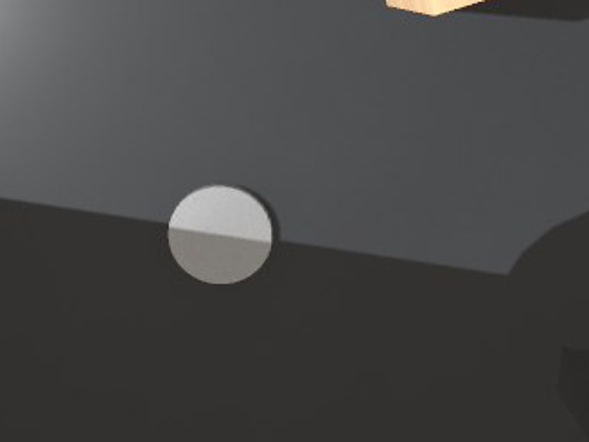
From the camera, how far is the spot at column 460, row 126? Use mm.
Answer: 133 millimeters.
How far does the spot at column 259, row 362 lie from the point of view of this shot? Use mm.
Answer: 148 millimeters.
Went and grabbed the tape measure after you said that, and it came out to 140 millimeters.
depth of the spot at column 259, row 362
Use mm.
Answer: 140 millimeters.
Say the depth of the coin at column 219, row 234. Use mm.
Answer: 129 millimeters.
